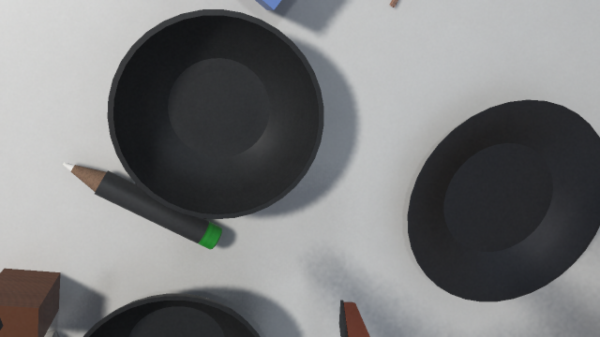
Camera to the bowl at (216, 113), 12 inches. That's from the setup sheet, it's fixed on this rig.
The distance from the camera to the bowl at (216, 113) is 12 inches.
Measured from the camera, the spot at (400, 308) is 14.9 inches away.
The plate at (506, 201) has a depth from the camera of 14.1 inches.
